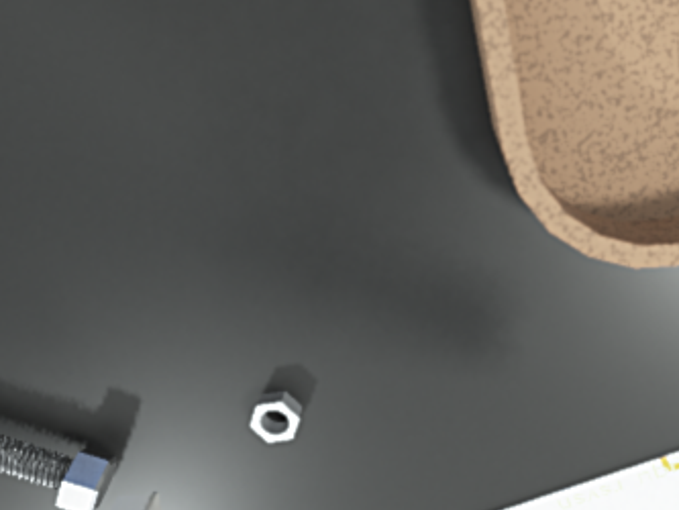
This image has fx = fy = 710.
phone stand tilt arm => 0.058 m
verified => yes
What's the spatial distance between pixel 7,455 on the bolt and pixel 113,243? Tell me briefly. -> Roughly 0.056 m.
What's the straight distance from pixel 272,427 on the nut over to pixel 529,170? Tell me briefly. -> approx 0.084 m
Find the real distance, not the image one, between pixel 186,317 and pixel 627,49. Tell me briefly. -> About 0.104 m apart.
